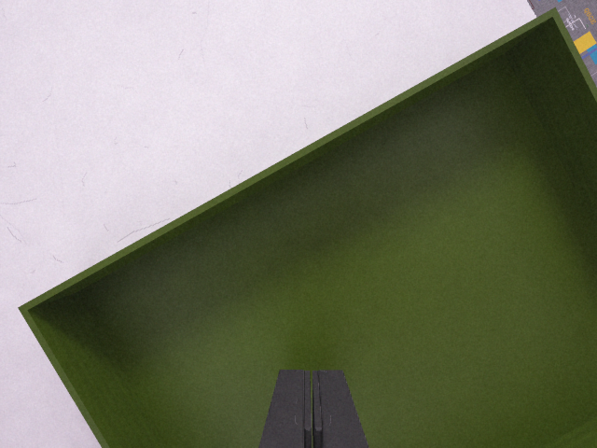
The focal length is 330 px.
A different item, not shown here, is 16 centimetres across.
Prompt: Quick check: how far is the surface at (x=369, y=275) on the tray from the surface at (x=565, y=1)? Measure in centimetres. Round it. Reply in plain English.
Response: That's roughly 97 centimetres.

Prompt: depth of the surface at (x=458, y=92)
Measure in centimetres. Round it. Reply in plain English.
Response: Roughly 12 centimetres from the viewpoint.

